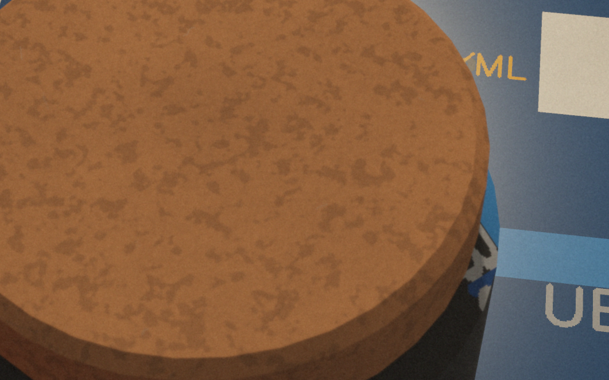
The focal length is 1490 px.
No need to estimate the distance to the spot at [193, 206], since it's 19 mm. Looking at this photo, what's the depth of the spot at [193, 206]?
Roughly 19cm. The 19 mm figure must have the wrong number or unit.
